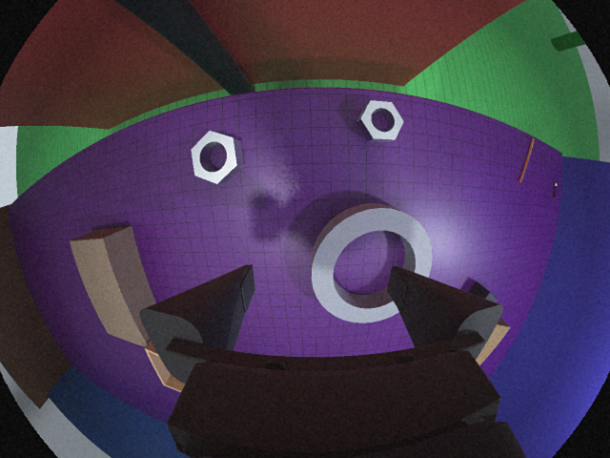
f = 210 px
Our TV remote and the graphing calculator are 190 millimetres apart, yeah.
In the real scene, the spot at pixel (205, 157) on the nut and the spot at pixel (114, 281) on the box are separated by 164 millimetres, point to point.
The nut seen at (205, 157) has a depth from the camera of 158 millimetres.
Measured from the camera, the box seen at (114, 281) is 151 millimetres away.
